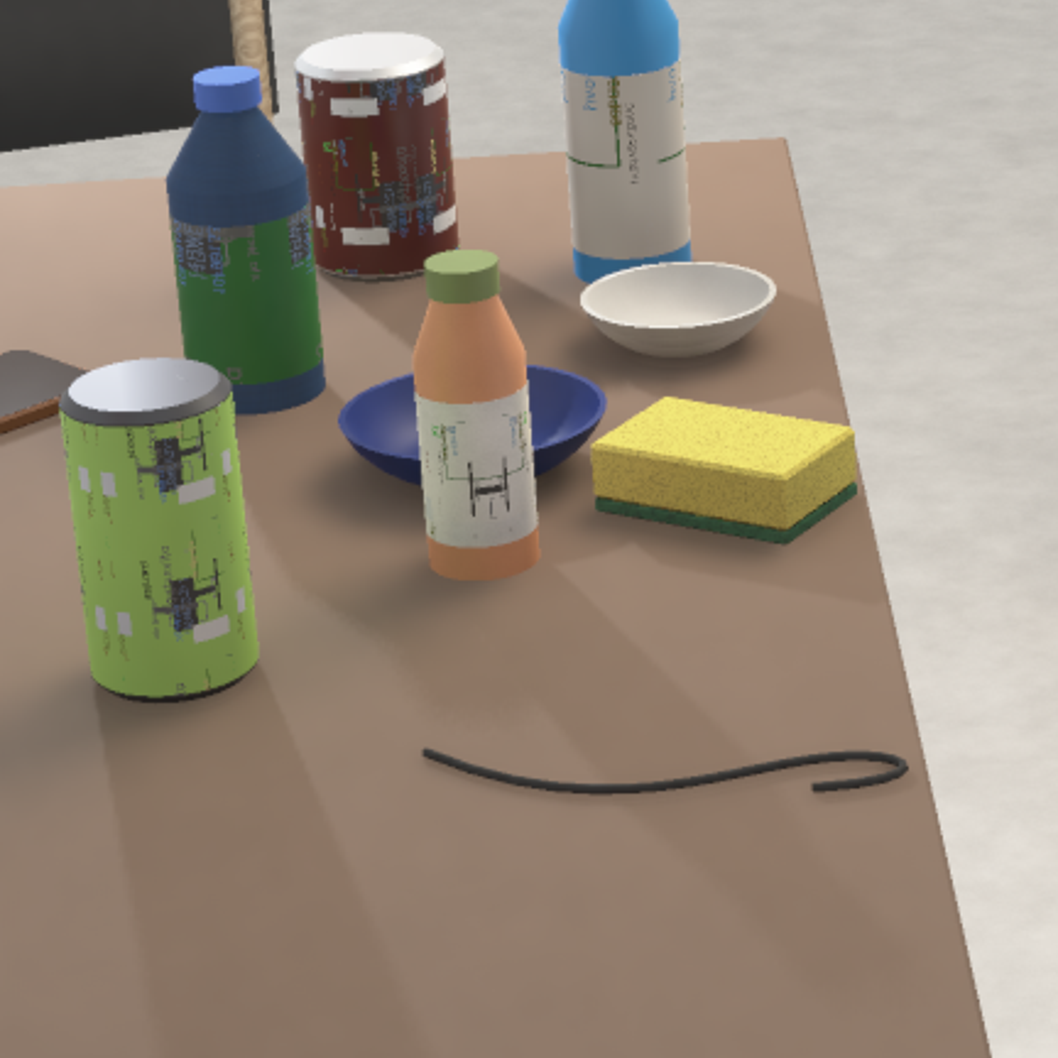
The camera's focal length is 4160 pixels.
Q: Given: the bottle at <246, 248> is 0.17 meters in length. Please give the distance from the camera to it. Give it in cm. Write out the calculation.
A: Physical size = 17.0 cm (as stated)
Opposite edges: (224, 66), (259, 412)
Size in the image = √((259 - 224)² + (412 - 66)²) = 348 px
Depth = focal length · physical size / size in the image = 4160 · 17.0 / 348 = 203.2 cm
